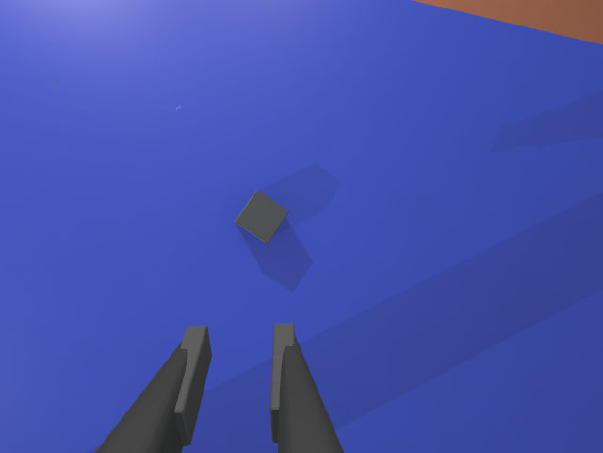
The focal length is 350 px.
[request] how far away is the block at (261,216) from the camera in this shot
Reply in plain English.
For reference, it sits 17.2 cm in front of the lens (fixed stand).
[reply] It's 17.2 cm.
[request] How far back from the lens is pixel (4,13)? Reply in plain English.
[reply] It's 16.4 cm away.
